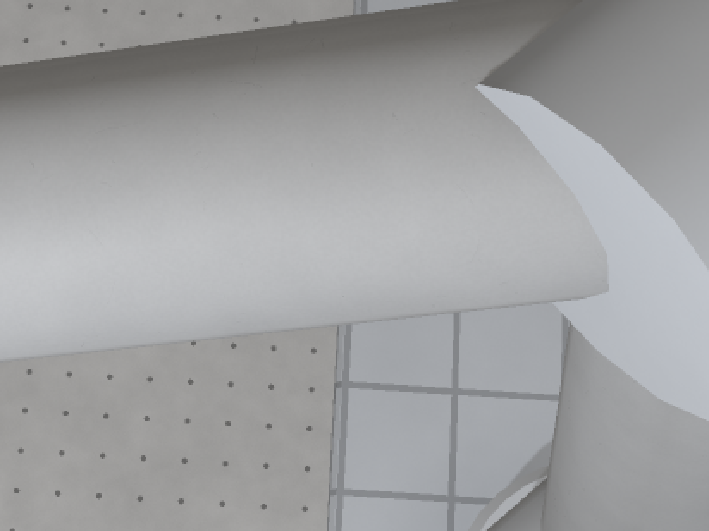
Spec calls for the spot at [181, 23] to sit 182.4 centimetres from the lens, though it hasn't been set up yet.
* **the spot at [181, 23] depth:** 157.1 centimetres
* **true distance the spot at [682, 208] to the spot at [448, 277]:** 6 centimetres
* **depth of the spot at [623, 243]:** 40.8 centimetres
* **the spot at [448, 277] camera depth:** 42.6 centimetres
